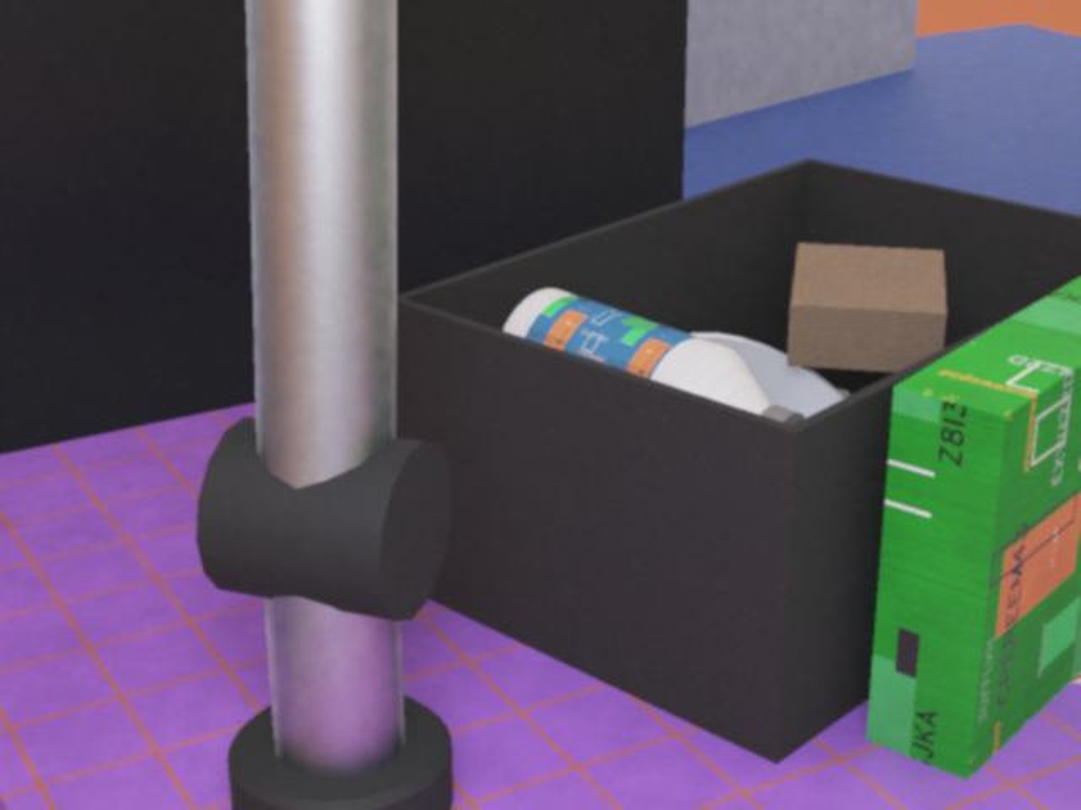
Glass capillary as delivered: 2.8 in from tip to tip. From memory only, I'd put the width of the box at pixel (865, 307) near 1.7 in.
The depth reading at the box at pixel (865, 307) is 39.3 in.
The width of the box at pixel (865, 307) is 3.3 in.
